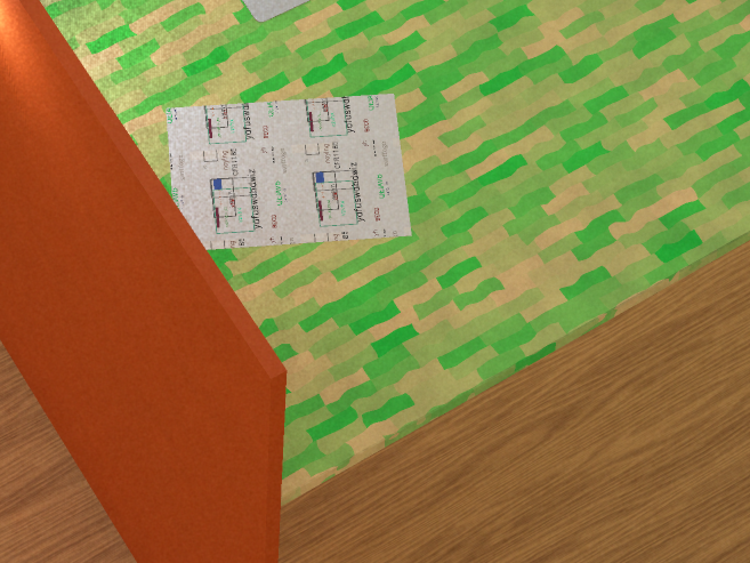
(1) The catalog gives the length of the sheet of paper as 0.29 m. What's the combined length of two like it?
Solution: 0.58 m
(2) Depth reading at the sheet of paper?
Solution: 3.39 m
